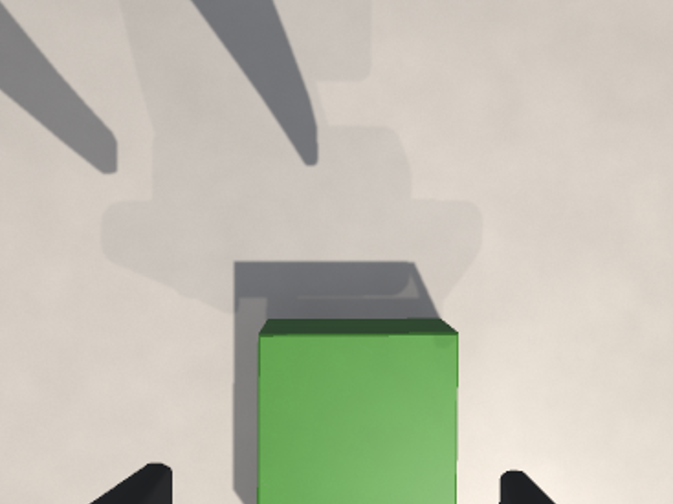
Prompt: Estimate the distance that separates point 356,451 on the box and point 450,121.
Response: 13.7 cm

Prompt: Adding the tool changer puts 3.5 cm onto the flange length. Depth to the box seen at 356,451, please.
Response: 22.2 cm

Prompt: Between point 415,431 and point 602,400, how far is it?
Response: 9.5 cm

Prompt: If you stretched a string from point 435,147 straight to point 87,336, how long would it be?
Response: 16.1 cm

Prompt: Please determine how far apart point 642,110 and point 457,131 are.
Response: 8.3 cm

